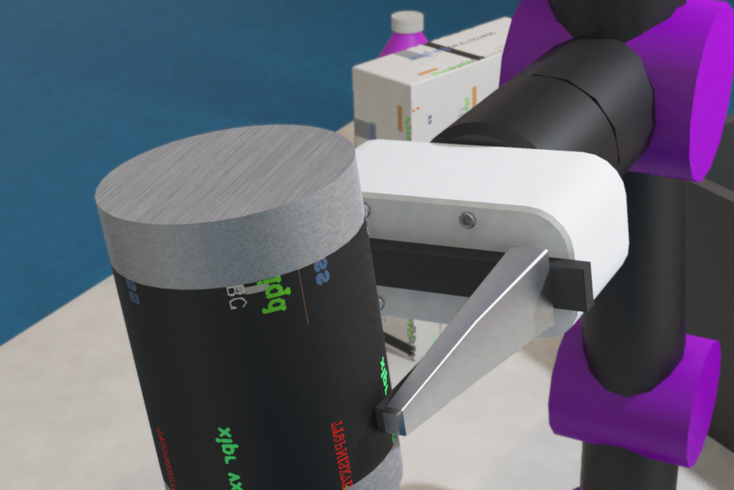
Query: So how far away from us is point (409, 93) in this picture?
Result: Roughly 86.3 centimetres
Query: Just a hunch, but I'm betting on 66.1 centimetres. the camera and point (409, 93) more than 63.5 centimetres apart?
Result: Yes
